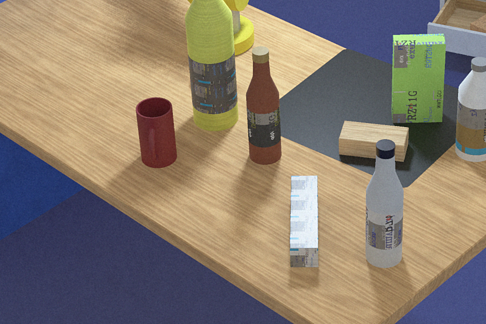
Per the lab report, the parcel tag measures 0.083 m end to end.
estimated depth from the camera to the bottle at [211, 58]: 2.34 m
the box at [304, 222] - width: 0.05 m
